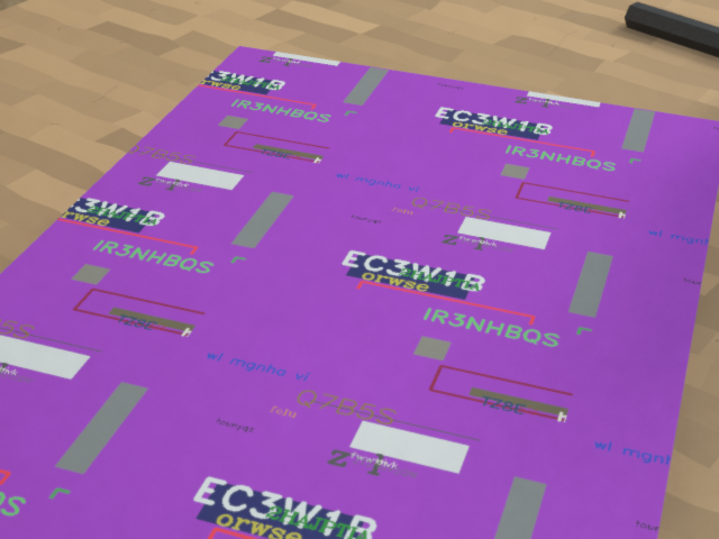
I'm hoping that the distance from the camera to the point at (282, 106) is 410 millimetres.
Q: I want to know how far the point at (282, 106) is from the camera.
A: 338 millimetres
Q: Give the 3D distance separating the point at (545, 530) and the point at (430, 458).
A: 26 millimetres
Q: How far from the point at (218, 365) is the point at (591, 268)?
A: 89 millimetres
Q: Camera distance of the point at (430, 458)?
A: 219 millimetres
